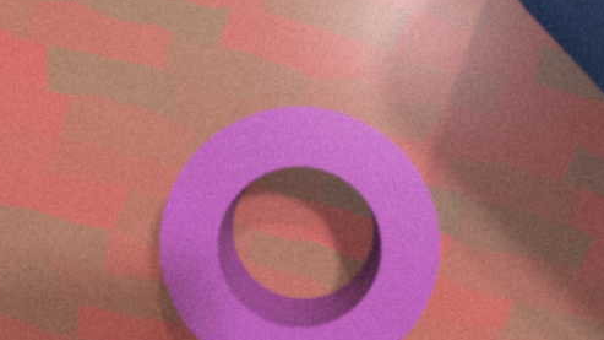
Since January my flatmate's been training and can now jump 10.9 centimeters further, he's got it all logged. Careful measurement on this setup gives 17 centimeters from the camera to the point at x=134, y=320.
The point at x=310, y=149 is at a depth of 13.9 centimeters.
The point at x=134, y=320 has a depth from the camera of 17 centimeters.
